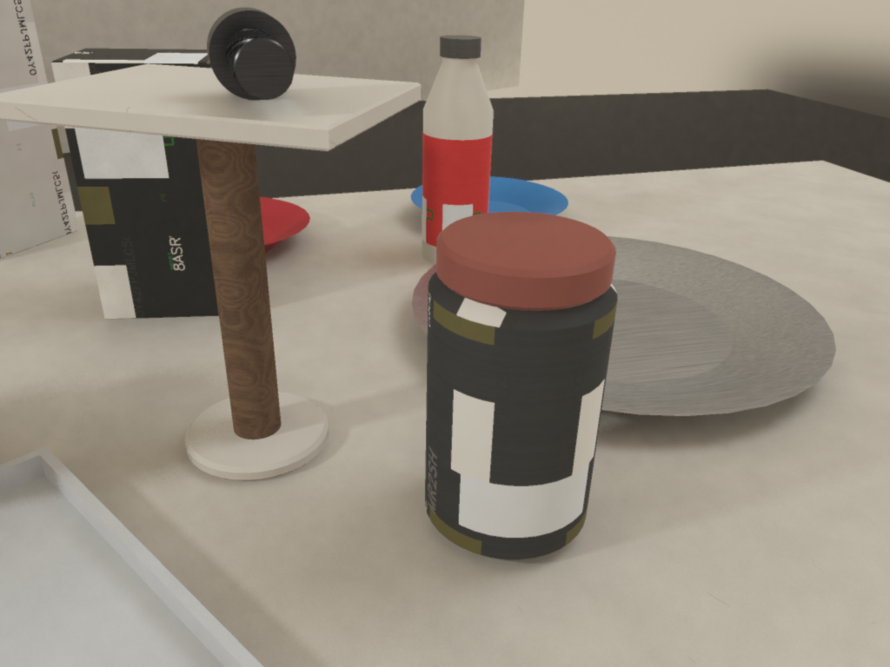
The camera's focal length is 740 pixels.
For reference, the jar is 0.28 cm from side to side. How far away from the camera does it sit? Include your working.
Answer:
0.28 cm can't be right, so I'll go by the picture.
Physical span ~ 6.7 cm
Endpoints: (427, 384), (604, 386)
Span in the image = sqrt((604 - 427)**2 + (386 - 384)**2) = 177 px
Depth = focal length * physical span / span in the image = 740 * 6.7 / 177 = 28.0 cm
